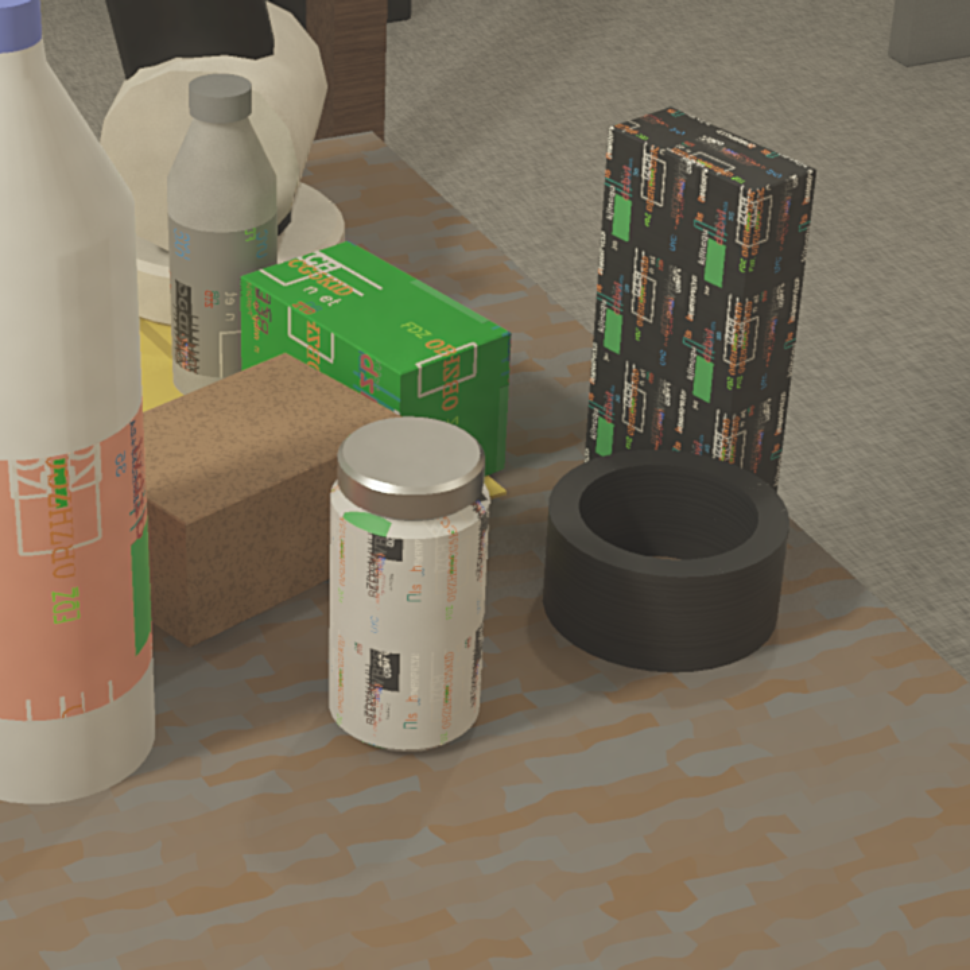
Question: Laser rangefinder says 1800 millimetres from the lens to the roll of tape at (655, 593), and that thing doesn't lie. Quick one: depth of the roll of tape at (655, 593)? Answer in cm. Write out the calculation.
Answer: Depth = 180.0 cm (from the question)
Answer: 180.0 cm
